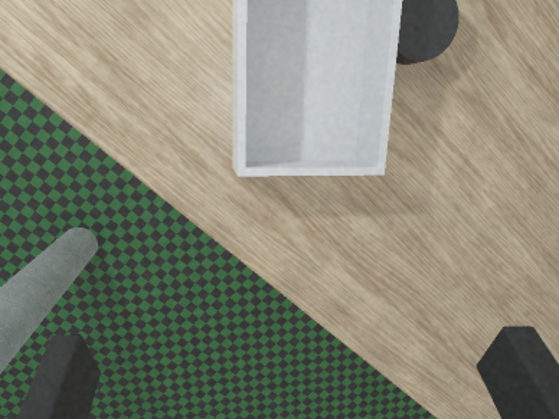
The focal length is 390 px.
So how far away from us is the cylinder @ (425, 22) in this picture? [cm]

The camera depth at the cylinder @ (425, 22) is 34.9 cm.

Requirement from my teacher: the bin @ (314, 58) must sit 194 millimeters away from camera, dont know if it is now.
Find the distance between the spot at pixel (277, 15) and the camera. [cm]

The camera sees the spot at pixel (277, 15) at a depth of 34.5 cm.

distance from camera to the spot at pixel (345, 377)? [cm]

The range from the camera to the spot at pixel (345, 377) is 119.9 cm.

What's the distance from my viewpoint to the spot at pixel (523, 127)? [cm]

The distance between the lens and the spot at pixel (523, 127) is 41.7 cm.

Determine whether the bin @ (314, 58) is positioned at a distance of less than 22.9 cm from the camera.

No

